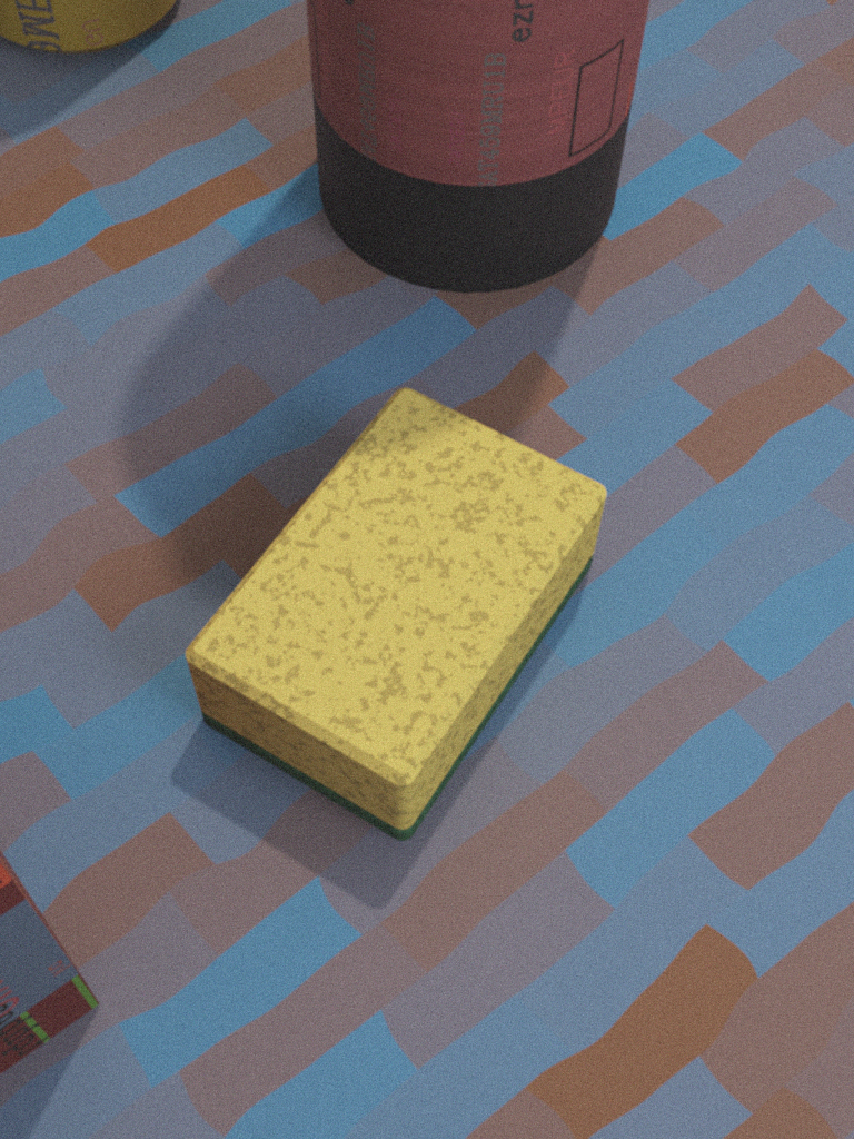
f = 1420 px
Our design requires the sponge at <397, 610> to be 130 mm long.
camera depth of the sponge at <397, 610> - 305 mm.
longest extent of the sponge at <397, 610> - 92 mm.
